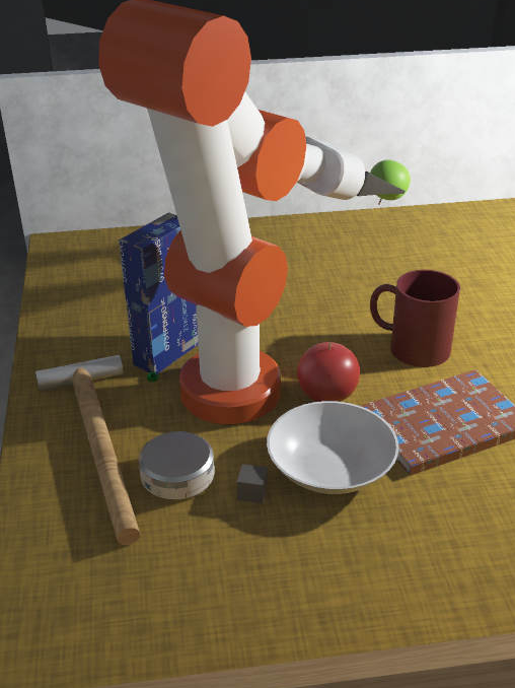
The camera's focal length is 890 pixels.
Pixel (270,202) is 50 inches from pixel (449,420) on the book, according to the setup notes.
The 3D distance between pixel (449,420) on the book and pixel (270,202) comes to 50 inches.
